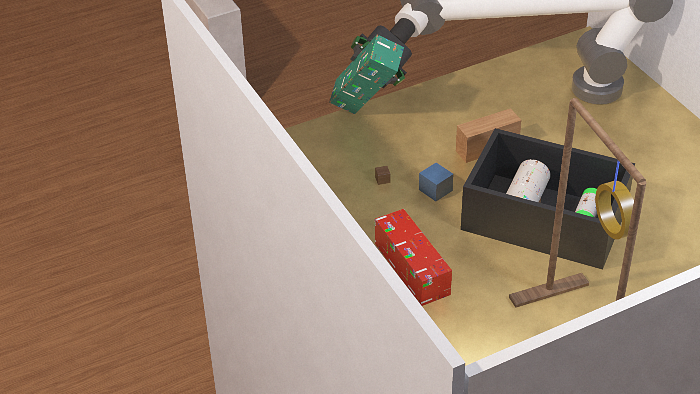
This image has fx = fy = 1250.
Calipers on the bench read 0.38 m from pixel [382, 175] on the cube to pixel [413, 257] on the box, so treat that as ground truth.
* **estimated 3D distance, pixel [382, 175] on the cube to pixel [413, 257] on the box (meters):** 0.38
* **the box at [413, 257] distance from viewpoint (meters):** 3.05
